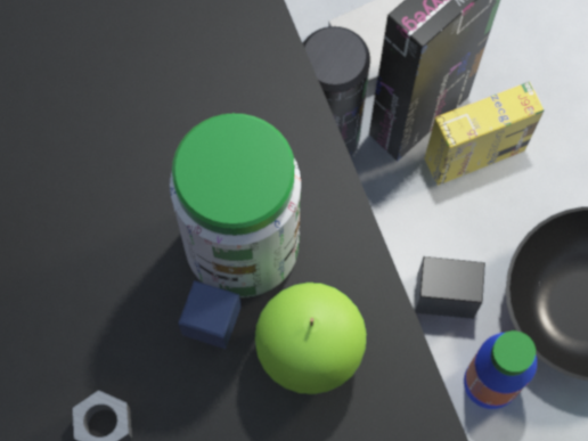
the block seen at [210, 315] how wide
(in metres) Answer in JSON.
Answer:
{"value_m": 0.031}
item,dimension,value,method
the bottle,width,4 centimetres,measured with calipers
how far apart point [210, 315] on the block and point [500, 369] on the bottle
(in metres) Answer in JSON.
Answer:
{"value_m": 0.228}
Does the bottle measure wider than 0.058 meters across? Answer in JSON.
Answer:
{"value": false}
